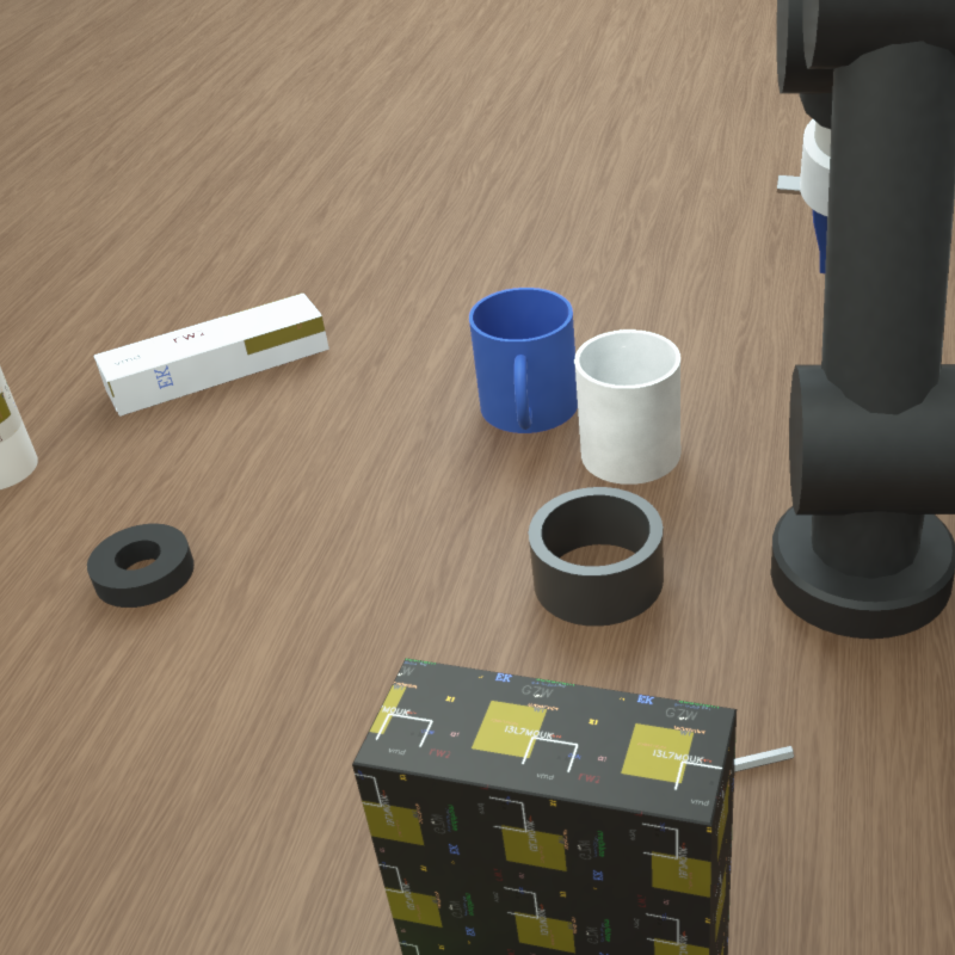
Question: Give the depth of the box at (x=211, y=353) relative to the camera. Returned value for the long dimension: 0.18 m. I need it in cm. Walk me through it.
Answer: Actual size ≈ 18.0 cm (your figure)
Edges: (105, 386), (322, 317)
Apparent size = sqrt((322 - 105)^2 + (386 - 317)^2) = 228 px
Focal length ≈ 1250 px
Depth = focal length * actual size / apparent size = 1250 * 18.0 / 228 = 98.7 cm
